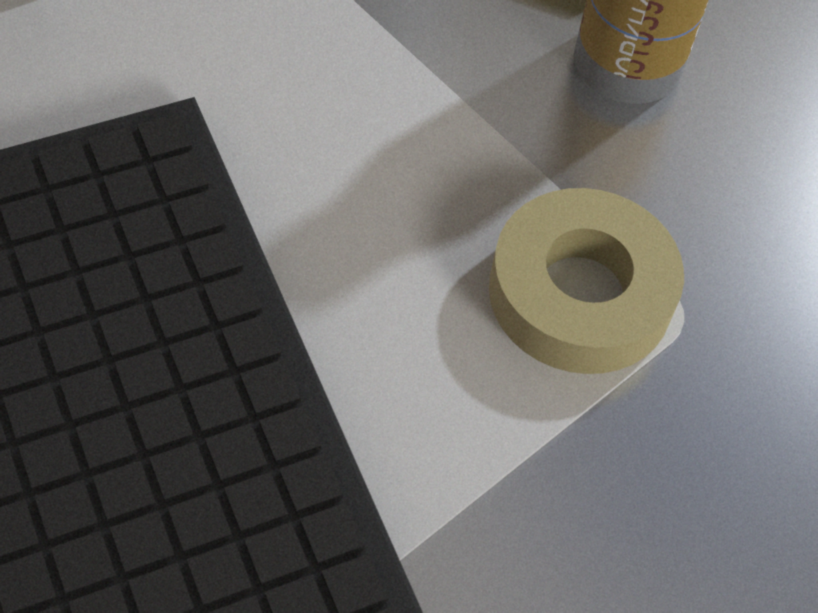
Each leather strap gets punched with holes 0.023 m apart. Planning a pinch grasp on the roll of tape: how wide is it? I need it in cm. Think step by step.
Distance ≈ 52.7 cm
Opposite edges: (494, 255), (676, 306)
Size in pixels = √((676 − 494)² + (306 − 255)²) = 189 px
Focal length ≈ 1470 px
Actual size = distance × size in pixels ÷ focal length = 52.7 × 189 ÷ 1470 = 6.8 cm
